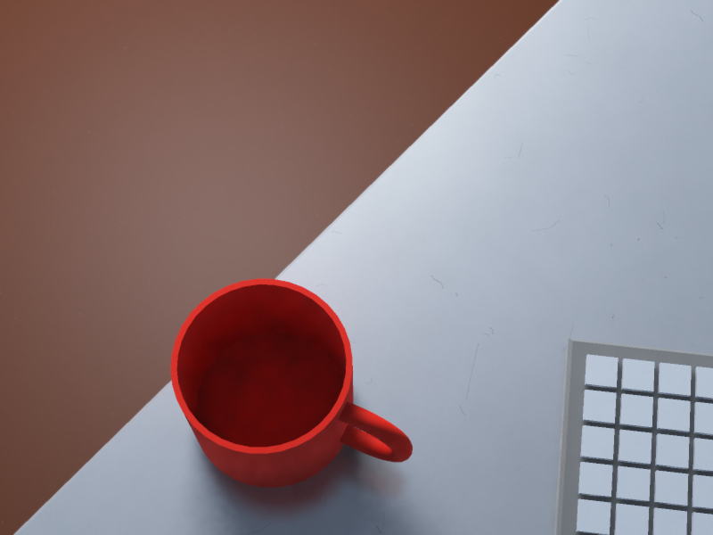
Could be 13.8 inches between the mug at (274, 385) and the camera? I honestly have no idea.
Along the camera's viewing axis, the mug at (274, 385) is 27.1 inches out.
